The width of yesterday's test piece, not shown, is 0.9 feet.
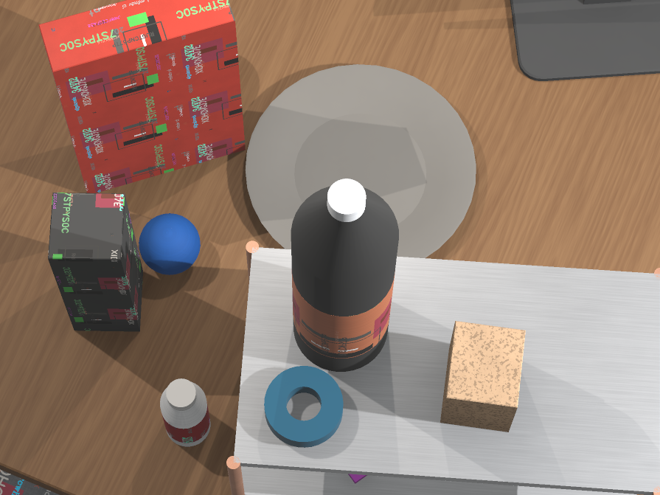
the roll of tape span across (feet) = 0.2
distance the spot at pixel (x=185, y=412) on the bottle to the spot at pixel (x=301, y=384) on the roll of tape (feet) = 0.7
